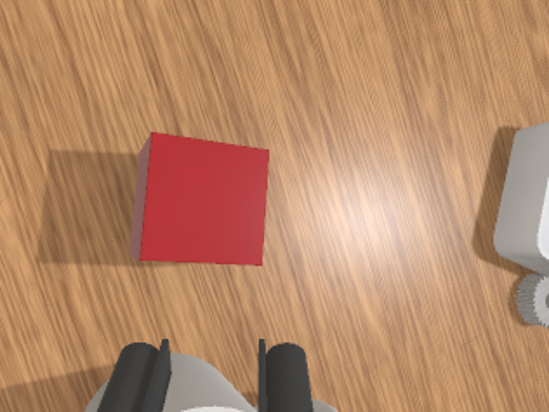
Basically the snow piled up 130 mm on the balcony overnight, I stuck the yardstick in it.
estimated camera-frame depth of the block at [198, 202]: 180 mm.
